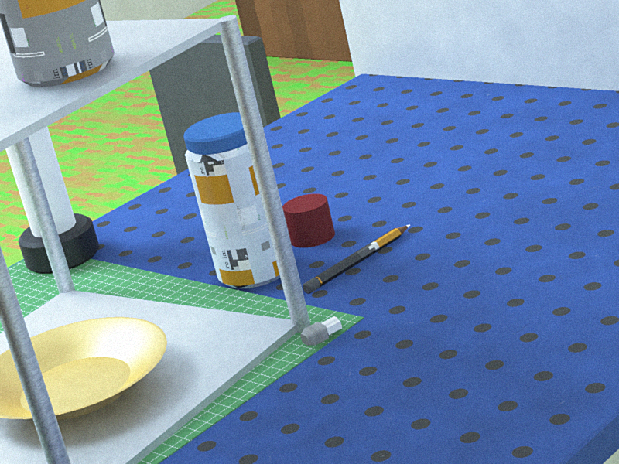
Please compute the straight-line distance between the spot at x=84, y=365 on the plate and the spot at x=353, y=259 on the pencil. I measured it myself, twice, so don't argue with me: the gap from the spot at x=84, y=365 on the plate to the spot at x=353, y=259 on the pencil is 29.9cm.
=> 29.9cm
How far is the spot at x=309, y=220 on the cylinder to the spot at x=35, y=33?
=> 47.6cm
